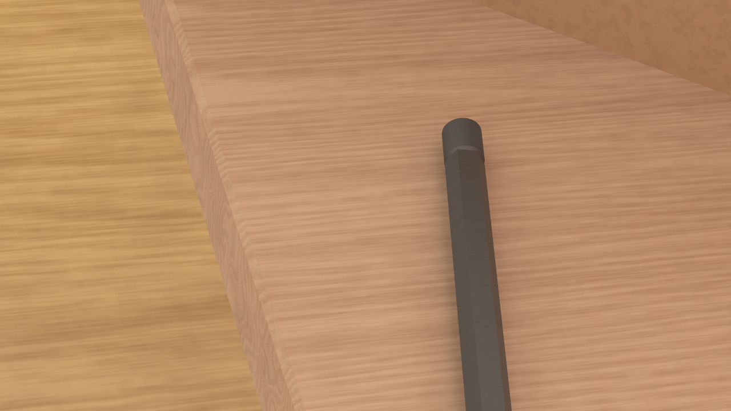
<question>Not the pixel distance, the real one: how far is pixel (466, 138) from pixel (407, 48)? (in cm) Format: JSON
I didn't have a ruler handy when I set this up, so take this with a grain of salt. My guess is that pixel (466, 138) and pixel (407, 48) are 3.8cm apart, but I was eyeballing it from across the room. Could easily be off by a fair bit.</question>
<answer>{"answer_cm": 5.5}</answer>
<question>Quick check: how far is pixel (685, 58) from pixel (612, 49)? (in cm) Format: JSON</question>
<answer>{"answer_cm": 2.2}</answer>
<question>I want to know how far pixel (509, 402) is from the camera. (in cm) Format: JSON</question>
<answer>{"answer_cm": 44.6}</answer>
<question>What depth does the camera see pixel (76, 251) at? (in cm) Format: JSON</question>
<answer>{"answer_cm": 135.2}</answer>
